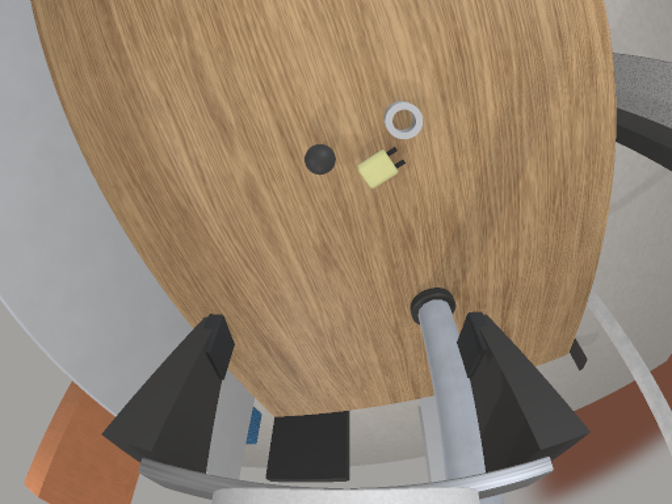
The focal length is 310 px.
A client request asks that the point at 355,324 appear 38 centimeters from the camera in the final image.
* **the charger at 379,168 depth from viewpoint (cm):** 40.9
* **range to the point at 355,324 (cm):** 61.2
